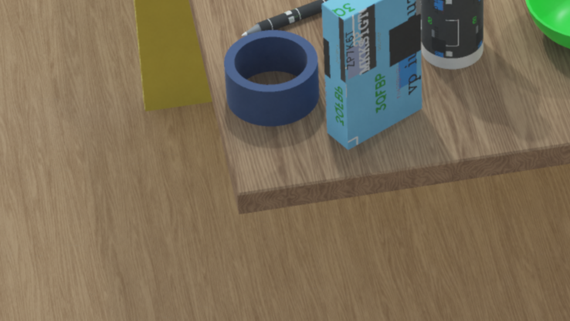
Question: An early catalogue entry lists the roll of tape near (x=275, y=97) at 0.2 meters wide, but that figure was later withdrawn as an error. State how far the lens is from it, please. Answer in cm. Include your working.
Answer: Physical span ~ 9.6 cm
Endpoints: (224, 80), (318, 76)
Span in the image = sqrt((318 - 224)**2 + (80 - 76)**2) = 94 px
Focal length ~ 2940 px
Distance = focal length * physical span / span in the image = 2940 * 9.6 / 94 = 300.3 cm
